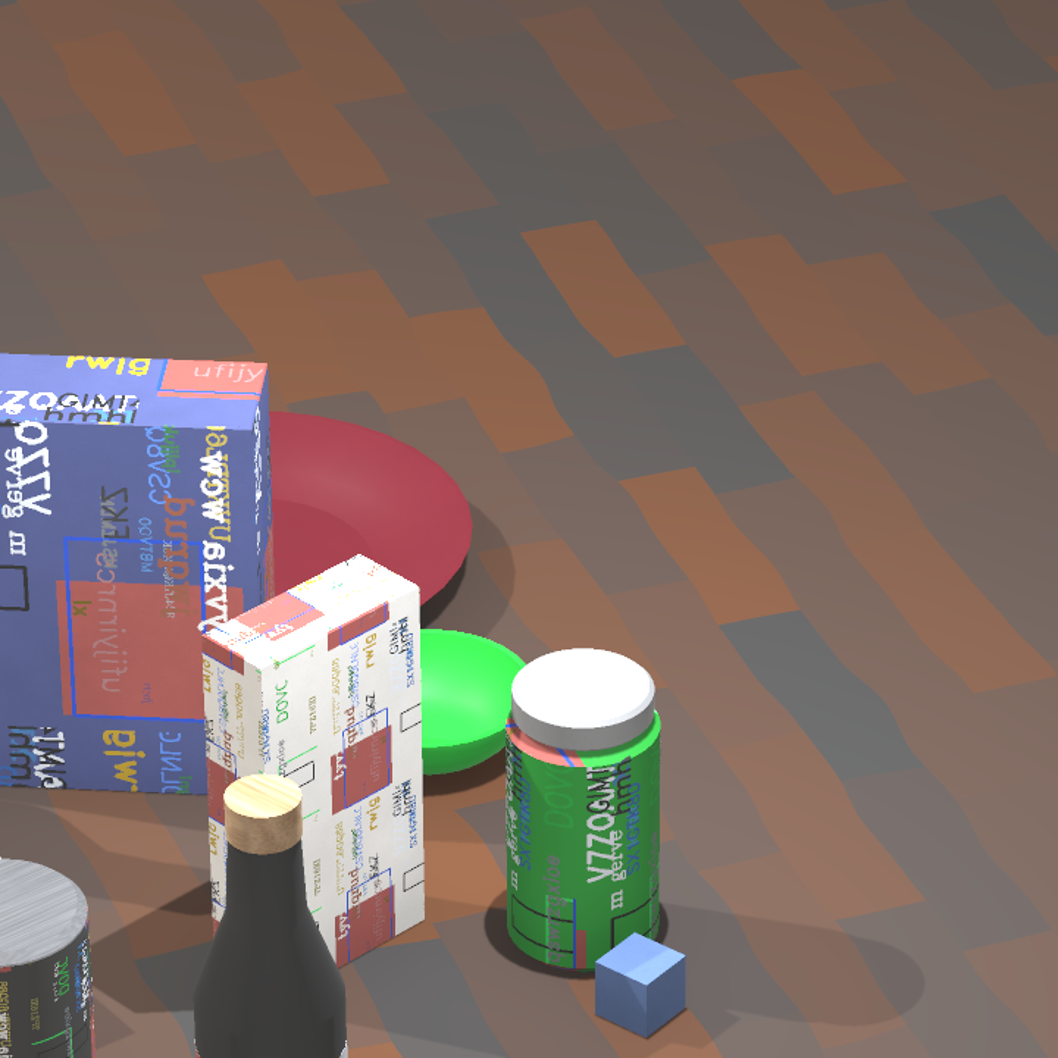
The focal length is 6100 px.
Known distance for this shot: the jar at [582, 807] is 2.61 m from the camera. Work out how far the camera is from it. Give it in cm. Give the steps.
Distance from the camera = 261.0 cm (given)
There's nothing to calculate: the depth is 261.0 cm.
